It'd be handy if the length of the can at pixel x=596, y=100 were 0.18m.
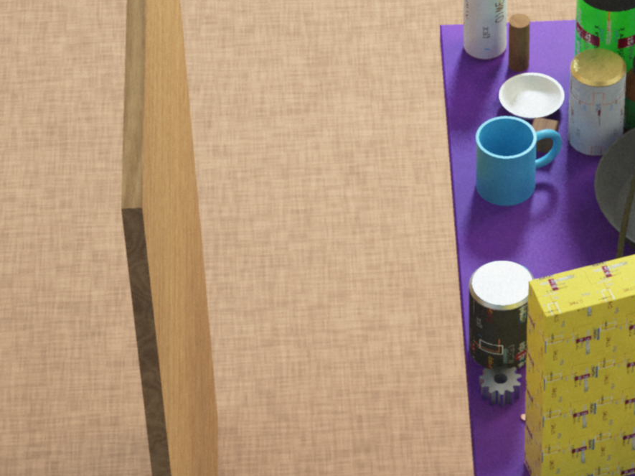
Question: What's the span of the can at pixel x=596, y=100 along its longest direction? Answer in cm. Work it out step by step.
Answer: Distance from the camera ≈ 366.6 cm
Opposite edges: (595, 156), (598, 48)
Size in pixels = √((598 − 595)² + (156 − 48)²) = 108 px
Focal length ≈ 3080 px
Actual size = distance from the camera × size in pixels / focal length = 366.6 × 108 / 3080 = 12.9 cm
